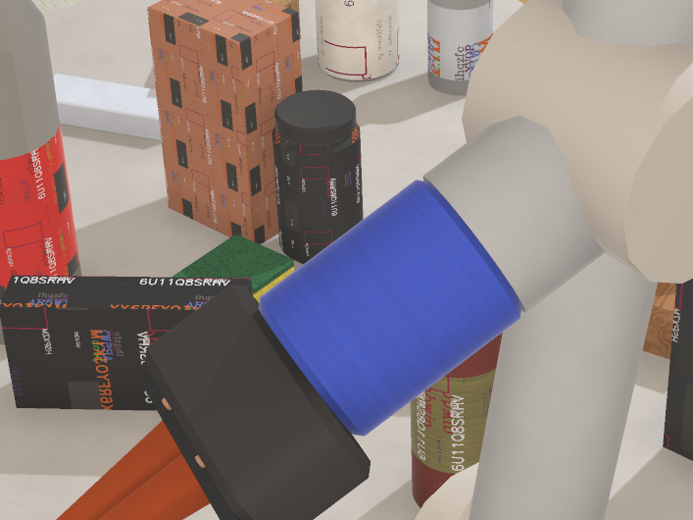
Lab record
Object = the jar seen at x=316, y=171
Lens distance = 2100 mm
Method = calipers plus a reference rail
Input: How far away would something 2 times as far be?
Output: 4200 mm
